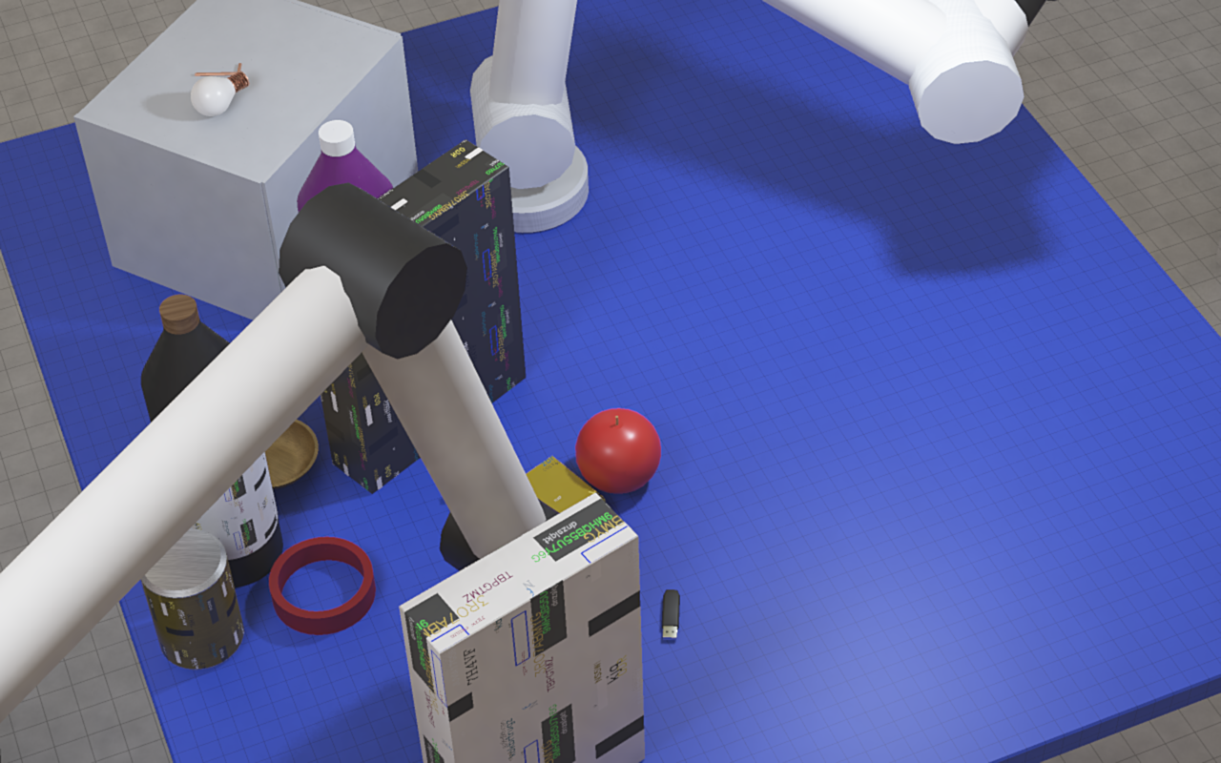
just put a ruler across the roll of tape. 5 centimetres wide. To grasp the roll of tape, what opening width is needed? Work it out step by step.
Real span ~ 5.0 cm, as given
No estimate is needed, so the answer is 5.0 cm.
